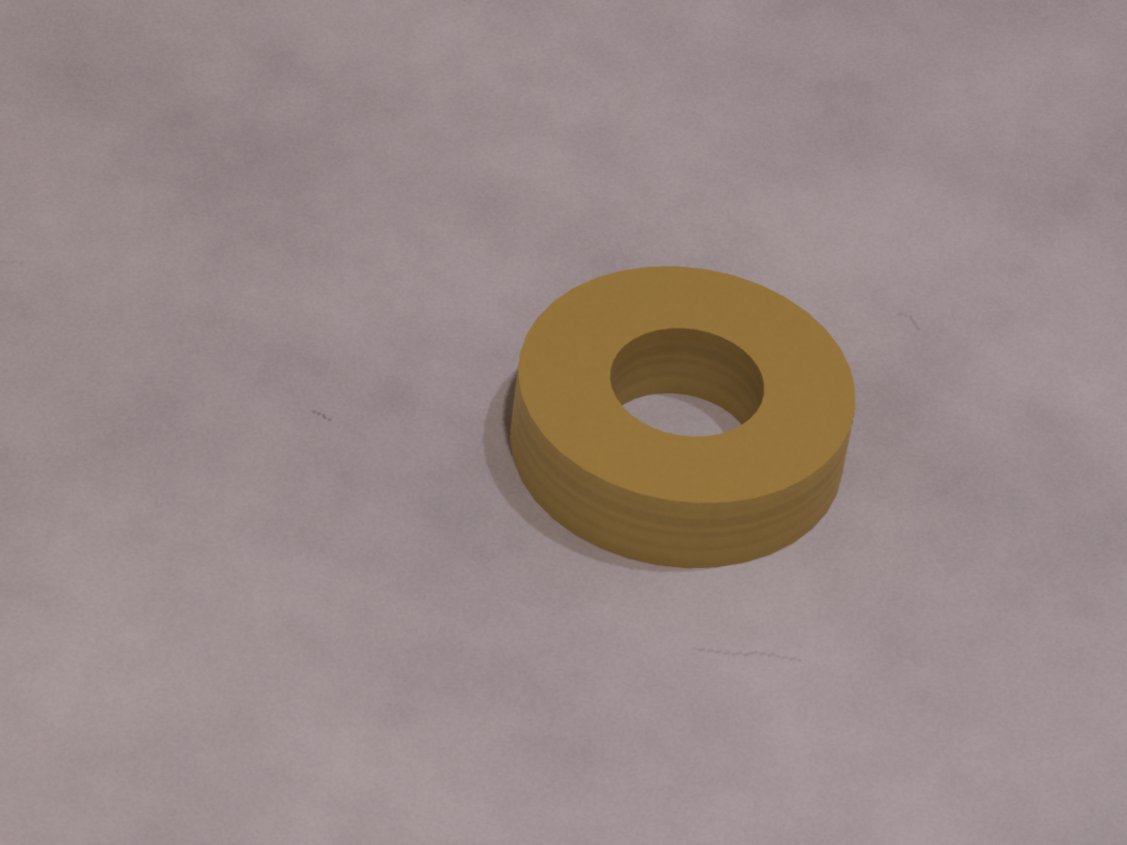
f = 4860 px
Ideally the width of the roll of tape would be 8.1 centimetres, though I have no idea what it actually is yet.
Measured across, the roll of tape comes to 6.9 centimetres.
